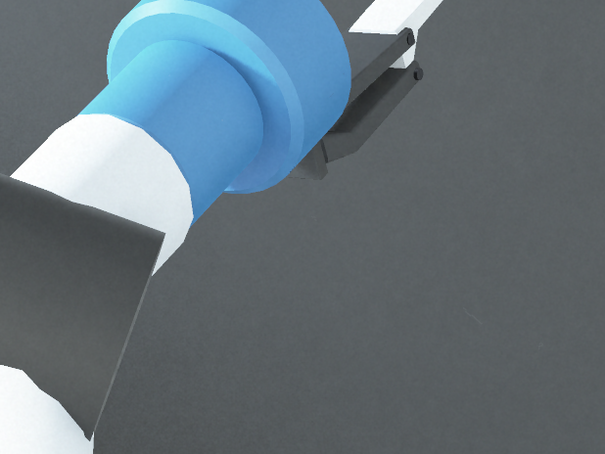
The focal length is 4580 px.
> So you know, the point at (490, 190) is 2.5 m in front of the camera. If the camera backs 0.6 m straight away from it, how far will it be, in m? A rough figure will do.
3.1
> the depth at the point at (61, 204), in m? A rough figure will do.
1.5
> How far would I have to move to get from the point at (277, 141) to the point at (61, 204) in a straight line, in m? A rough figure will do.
0.1
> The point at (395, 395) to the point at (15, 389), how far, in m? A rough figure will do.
1
